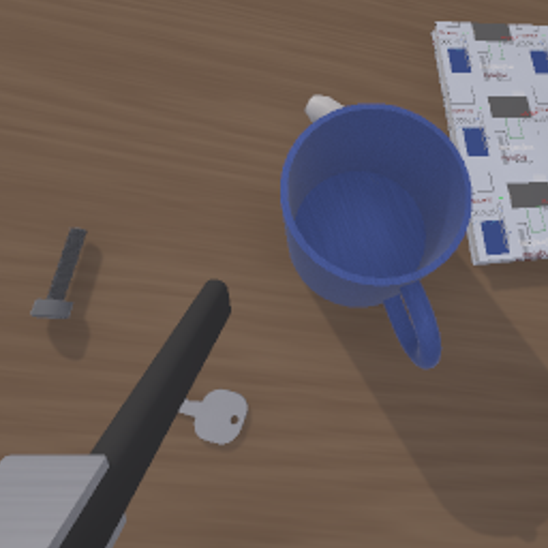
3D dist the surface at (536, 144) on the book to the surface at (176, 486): 0.27m
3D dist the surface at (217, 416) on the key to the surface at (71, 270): 0.1m
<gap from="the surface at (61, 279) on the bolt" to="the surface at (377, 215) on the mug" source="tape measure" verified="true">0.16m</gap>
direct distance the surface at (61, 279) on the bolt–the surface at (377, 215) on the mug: 0.16m
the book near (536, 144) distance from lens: 0.25m
